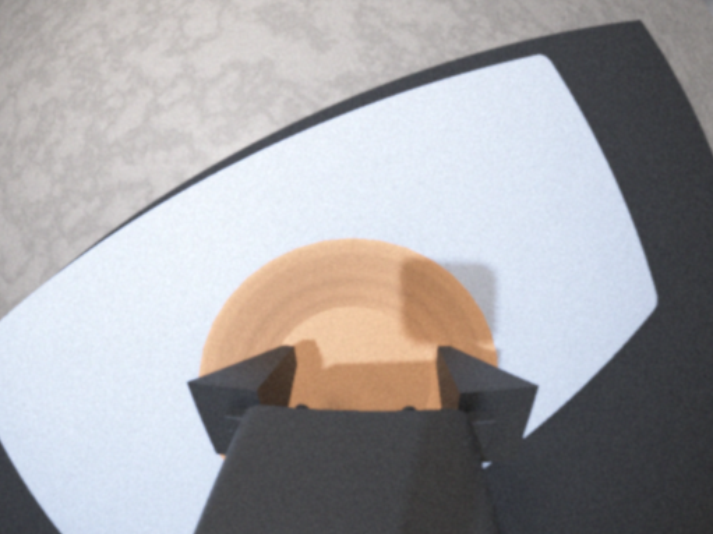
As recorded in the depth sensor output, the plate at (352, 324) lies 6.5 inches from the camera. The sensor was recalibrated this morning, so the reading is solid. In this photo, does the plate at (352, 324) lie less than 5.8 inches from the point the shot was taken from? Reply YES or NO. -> NO
